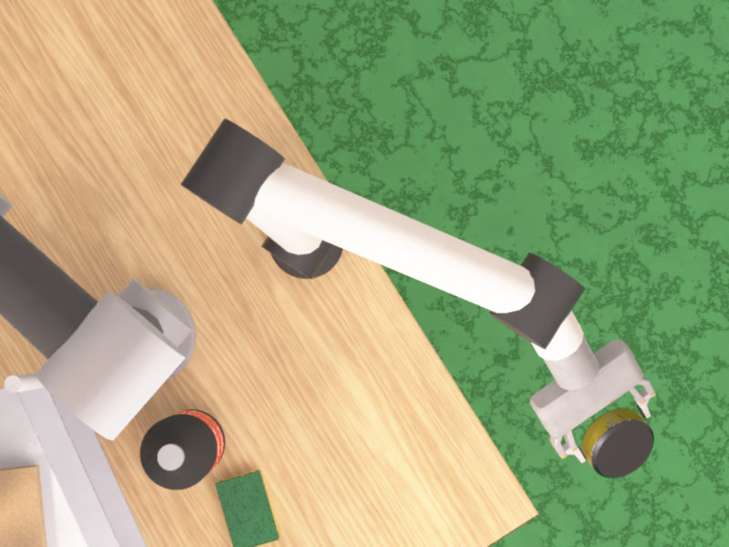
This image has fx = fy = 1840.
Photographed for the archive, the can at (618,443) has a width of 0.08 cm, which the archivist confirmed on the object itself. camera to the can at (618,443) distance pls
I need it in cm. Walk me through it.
0.08 cm can't be right, so I'll go by the picture.
Physical span ≈ 8.3 cm
Edge pixels: (593, 467), (642, 418)
Span in pixels = sqrt((642 - 593)^2 + (467 - 418)^2) = 69 px
Distance = focal length * physical span / span in pixels = 1840 * 8.3 / 69 = 221.3 cm
